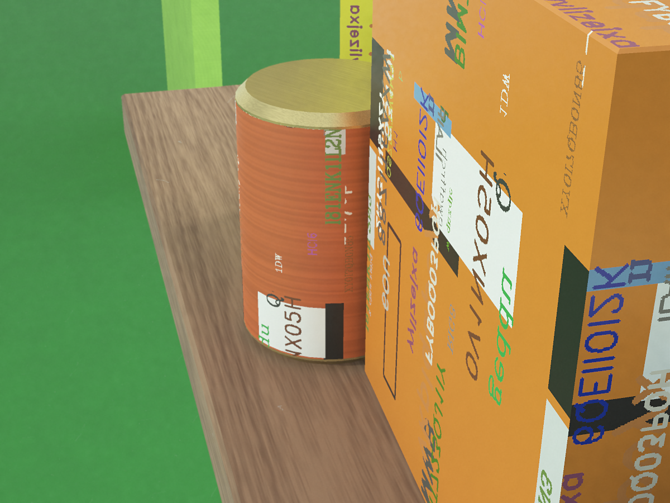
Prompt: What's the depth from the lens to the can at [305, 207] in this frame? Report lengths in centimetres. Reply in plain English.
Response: Depth: 41.1 cm.

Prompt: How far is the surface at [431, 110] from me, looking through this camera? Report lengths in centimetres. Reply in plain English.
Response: Roughly 32 cm from the viewpoint.

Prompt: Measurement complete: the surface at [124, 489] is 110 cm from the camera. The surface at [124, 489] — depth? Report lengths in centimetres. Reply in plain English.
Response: From what you told me, 110 cm.

